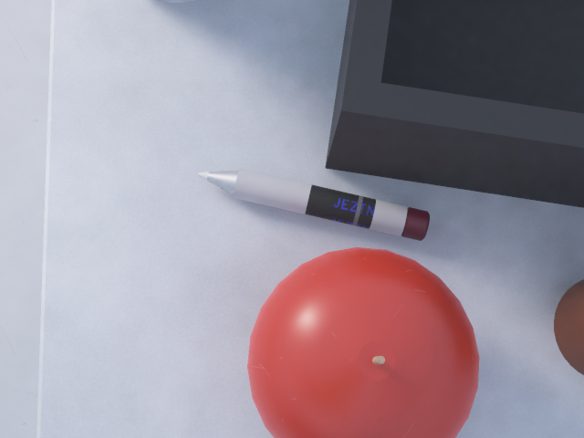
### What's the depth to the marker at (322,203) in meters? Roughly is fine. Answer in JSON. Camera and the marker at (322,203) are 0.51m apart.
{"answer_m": 0.51}

